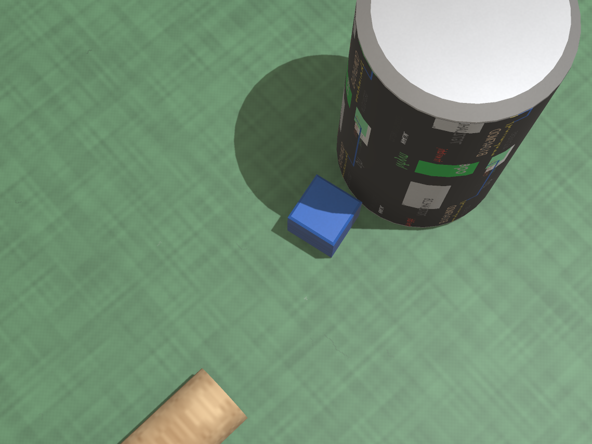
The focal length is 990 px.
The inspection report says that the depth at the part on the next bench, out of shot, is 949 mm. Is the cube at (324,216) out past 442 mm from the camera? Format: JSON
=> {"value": false}
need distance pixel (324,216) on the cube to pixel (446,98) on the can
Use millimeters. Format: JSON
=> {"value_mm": 106}
